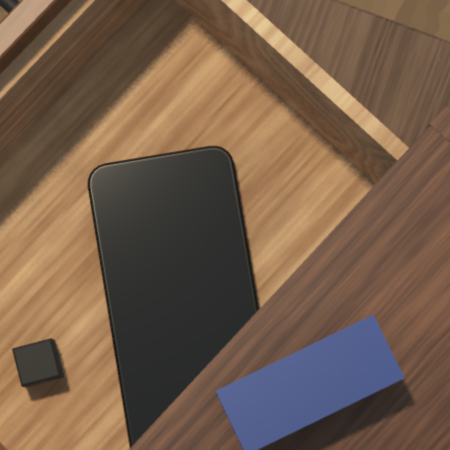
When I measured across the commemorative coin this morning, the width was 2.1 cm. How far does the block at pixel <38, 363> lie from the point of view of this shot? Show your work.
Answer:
Actual size ~ 2.2 cm
Edges: (16, 368), (59, 357)
Size in pixels = sqrt((59 - 16)**2 + (368 - 357)**2) = 44 px
Focal length ~ 1860 px
Distance from the camera = focal length * actual size / size in pixels = 1860 * 2.2 / 44 = 93.0 cm
